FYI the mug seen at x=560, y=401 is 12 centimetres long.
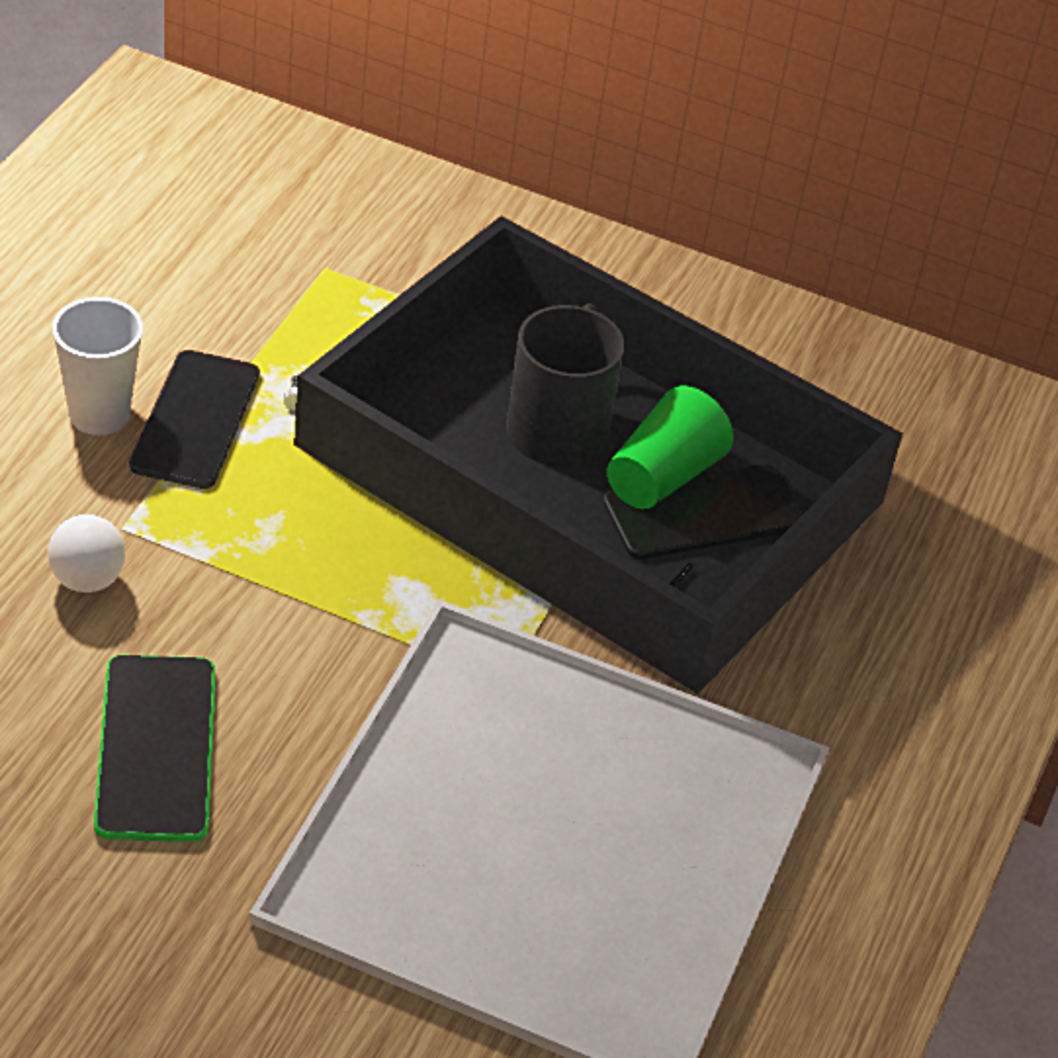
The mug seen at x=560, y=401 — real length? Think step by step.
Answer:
True size ≈ 12.0 cm (your figure)
There's nothing to calculate: the length is 12.0 cm.
